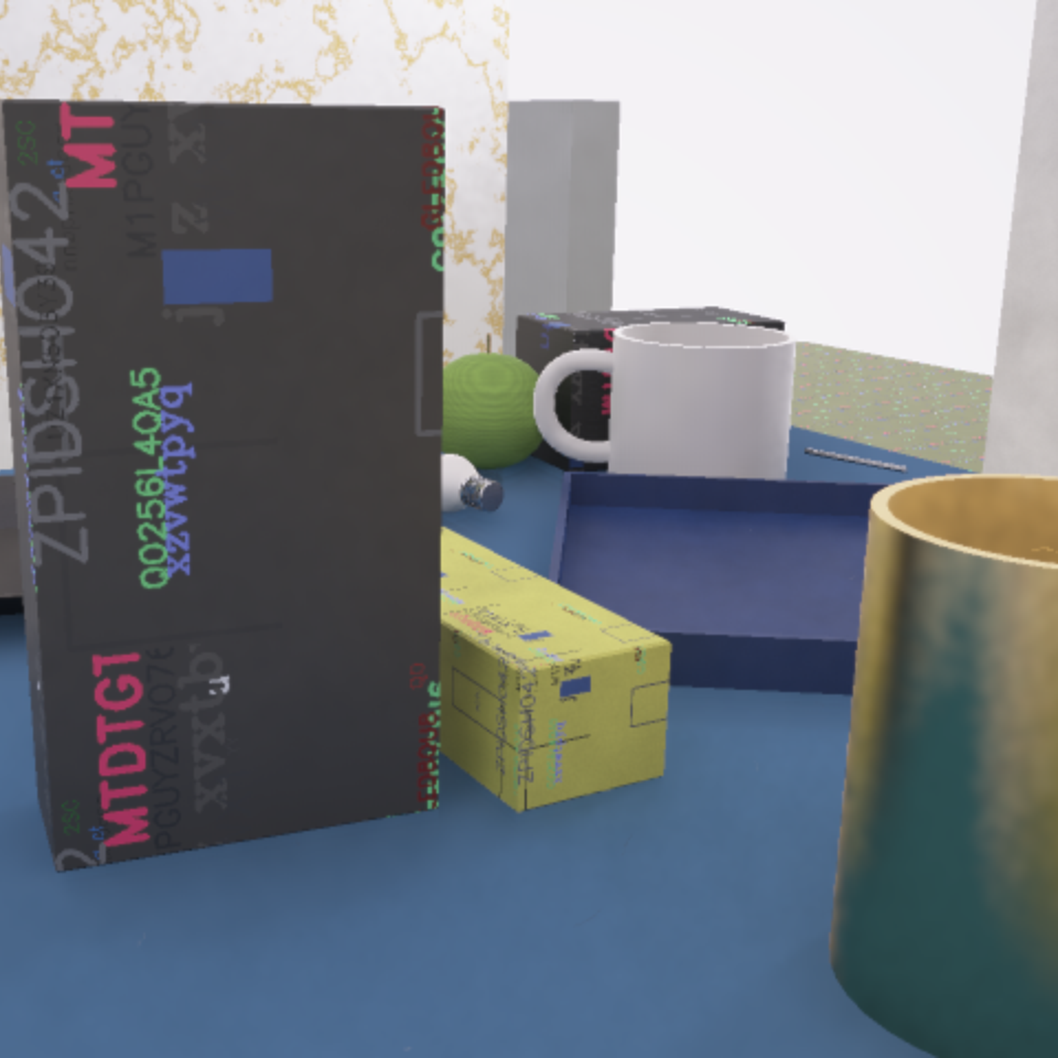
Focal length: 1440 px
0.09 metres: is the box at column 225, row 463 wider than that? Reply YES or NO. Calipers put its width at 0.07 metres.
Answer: NO
